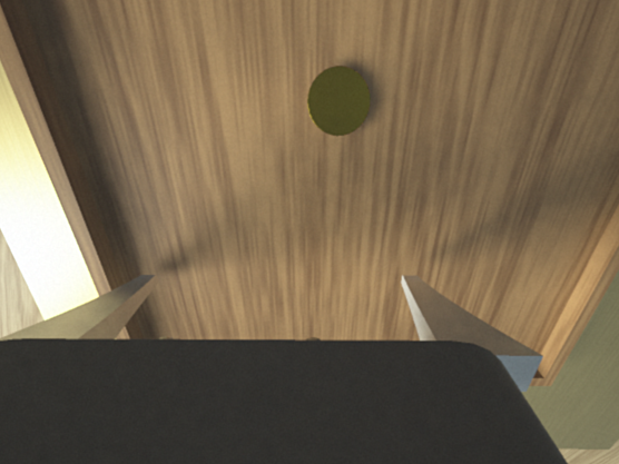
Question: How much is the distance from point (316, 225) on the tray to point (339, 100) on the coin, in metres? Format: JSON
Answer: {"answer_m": 0.045}

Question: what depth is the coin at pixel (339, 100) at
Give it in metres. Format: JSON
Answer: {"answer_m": 0.092}

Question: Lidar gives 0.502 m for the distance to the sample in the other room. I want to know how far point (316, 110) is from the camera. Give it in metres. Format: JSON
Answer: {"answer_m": 0.094}

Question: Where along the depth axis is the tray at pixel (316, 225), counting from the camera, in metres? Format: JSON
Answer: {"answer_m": 0.113}

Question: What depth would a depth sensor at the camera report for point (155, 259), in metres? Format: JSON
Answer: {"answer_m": 0.122}

